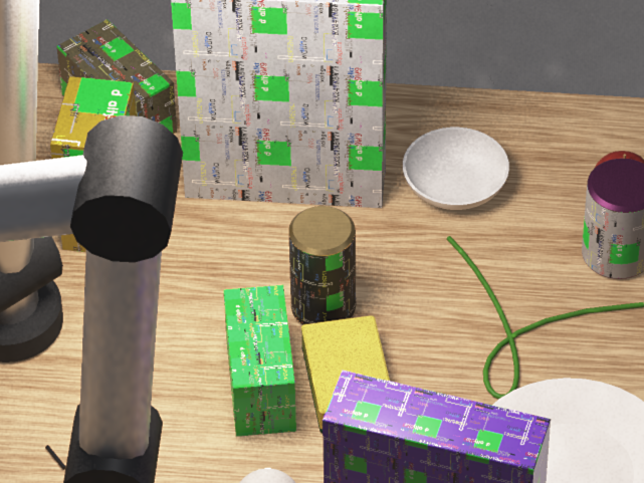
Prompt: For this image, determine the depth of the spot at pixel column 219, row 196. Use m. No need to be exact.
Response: 3.1 m

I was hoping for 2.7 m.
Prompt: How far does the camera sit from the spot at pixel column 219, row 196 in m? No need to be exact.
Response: 3.1 m

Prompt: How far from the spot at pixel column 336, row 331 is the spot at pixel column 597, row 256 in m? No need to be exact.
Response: 0.3 m

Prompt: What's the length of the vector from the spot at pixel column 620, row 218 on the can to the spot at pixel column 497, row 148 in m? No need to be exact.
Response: 0.2 m

